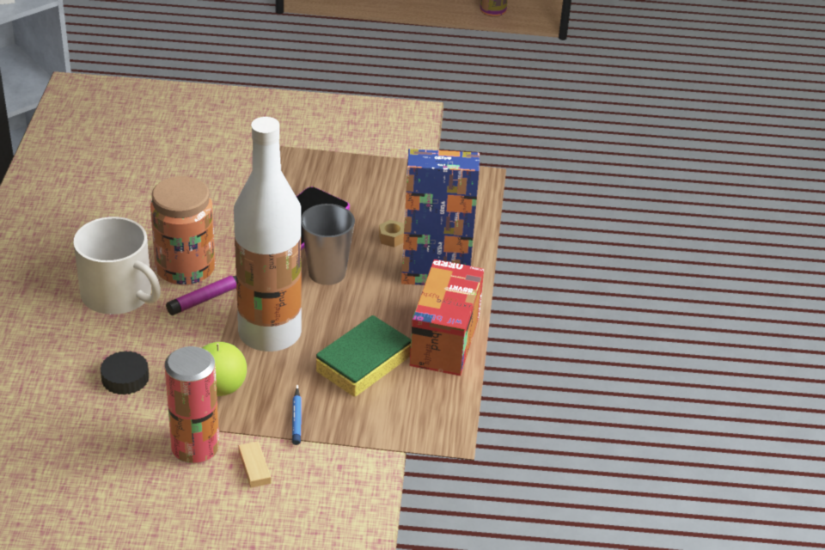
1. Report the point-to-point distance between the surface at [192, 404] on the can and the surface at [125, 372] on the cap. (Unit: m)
0.17 metres.
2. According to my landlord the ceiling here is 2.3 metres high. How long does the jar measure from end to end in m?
0.14 metres.
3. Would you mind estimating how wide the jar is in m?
0.07 metres.
